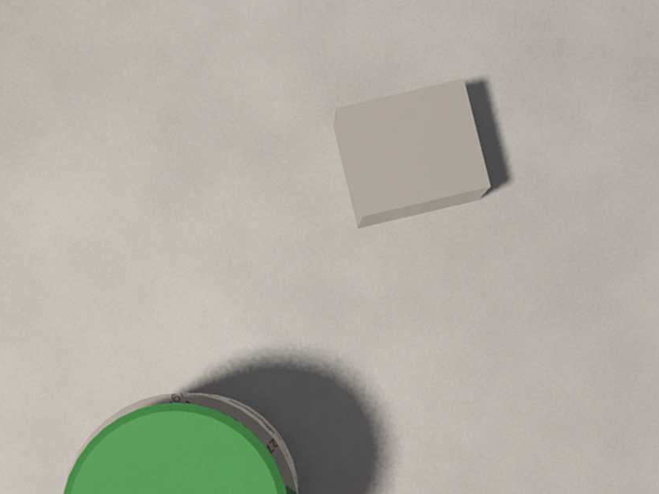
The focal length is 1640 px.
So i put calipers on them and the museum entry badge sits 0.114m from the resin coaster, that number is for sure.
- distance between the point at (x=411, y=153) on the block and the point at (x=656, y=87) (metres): 0.091
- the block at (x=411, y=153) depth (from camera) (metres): 0.482
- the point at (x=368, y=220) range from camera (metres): 0.495
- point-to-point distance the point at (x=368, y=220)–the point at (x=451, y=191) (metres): 0.029
